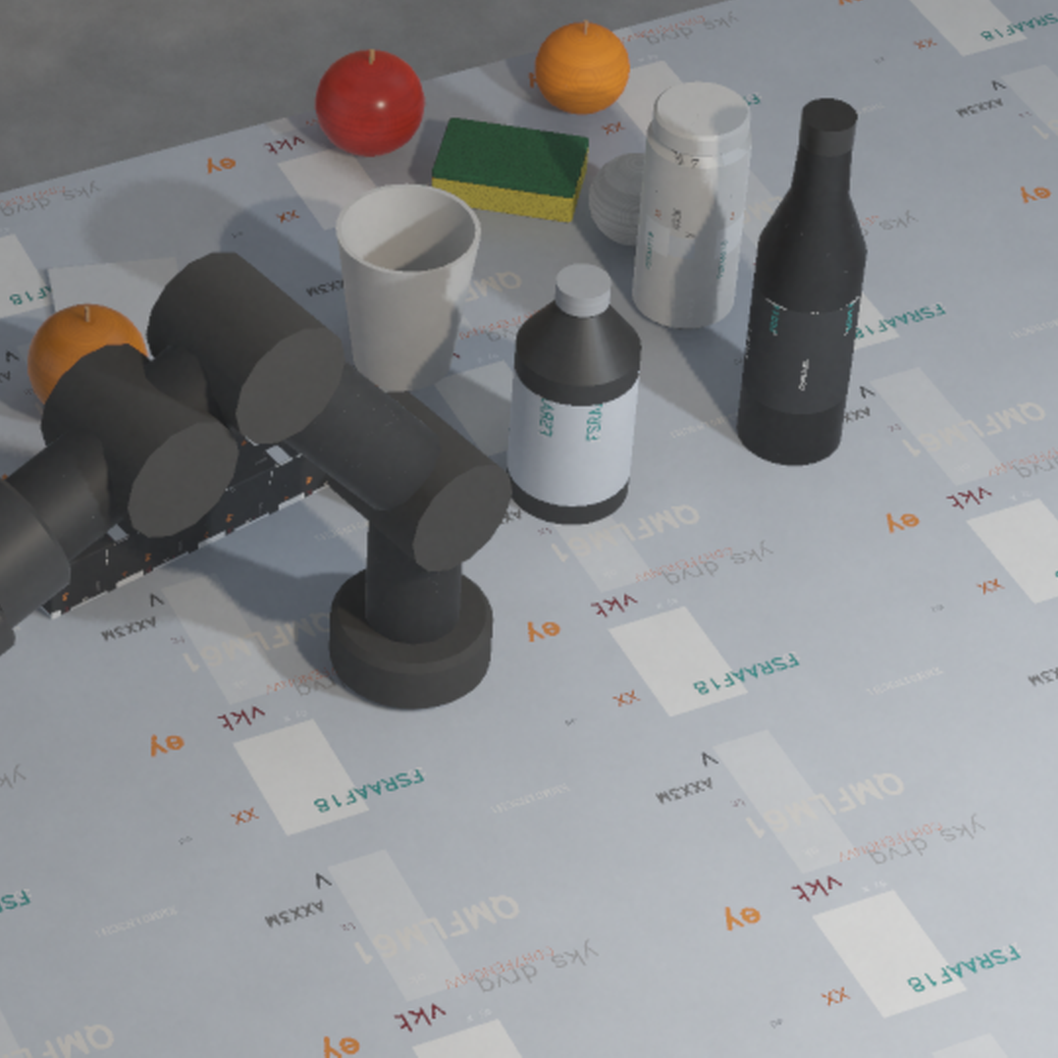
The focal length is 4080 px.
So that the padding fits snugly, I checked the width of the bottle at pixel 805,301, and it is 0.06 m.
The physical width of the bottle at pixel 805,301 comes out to 0.06 m.
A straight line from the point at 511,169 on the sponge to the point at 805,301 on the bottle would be 0.3 m long.
